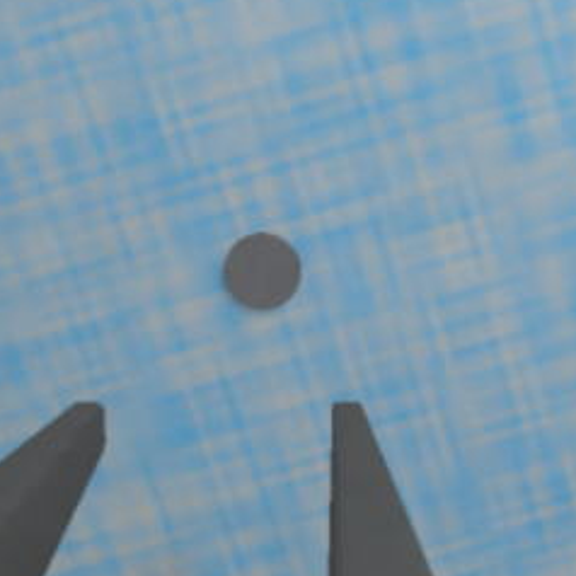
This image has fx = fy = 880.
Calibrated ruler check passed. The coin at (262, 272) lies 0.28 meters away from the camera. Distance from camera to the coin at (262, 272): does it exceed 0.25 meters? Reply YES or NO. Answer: YES
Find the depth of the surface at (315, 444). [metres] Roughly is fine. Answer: Depth: 0.3 meters.
